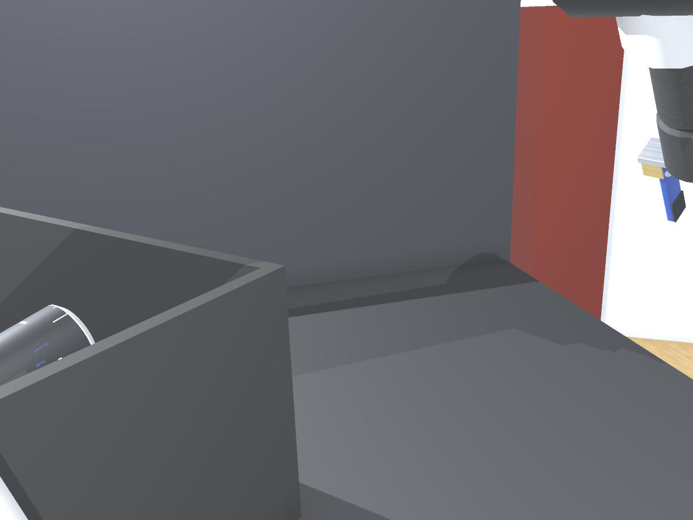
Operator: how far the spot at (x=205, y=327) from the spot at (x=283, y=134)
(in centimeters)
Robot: approx 59.9 cm
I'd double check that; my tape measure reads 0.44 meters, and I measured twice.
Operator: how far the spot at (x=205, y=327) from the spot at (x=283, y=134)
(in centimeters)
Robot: It's 44 cm.
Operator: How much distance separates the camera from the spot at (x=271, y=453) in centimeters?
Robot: The camera is 40.4 cm from the spot at (x=271, y=453).
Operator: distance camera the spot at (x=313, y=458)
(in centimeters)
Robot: It's 49.7 cm away.
